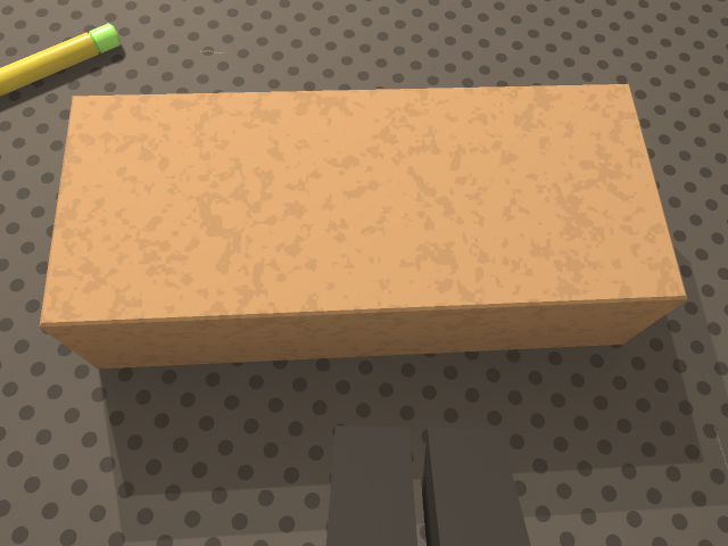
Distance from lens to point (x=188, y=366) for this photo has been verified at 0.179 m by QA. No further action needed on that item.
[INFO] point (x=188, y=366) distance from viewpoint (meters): 0.179
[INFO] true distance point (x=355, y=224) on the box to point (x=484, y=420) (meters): 0.067
